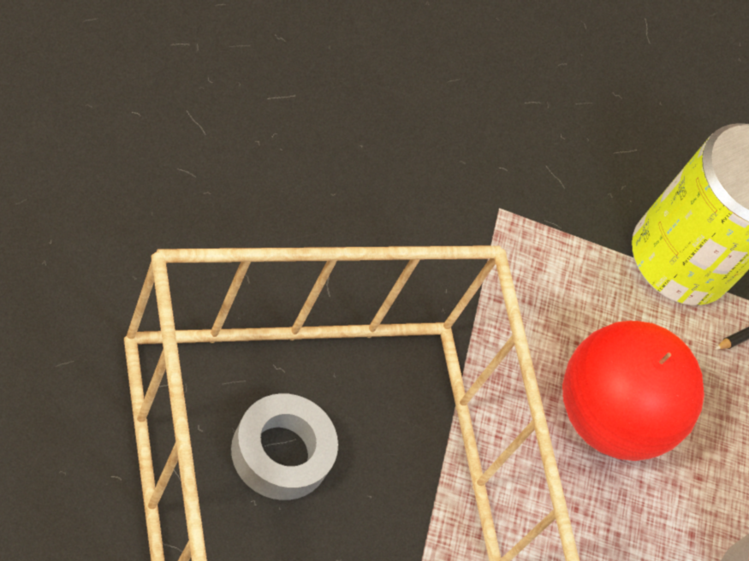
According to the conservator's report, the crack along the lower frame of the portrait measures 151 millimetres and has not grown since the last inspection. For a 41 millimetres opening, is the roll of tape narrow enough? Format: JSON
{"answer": false}

